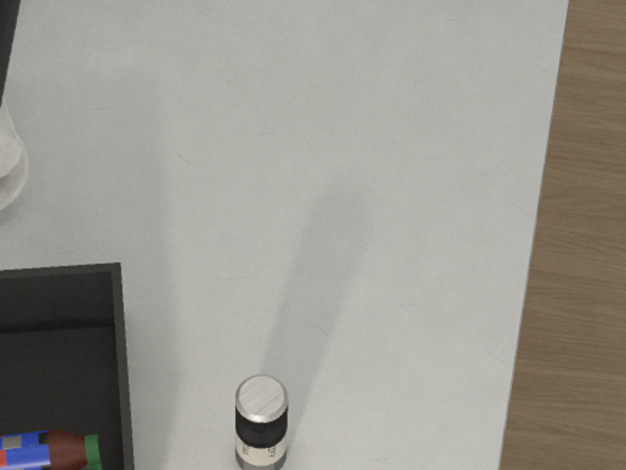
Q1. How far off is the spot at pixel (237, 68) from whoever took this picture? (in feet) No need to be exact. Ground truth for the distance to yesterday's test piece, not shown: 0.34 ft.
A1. 12

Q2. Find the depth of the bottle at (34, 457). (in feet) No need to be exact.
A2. 11

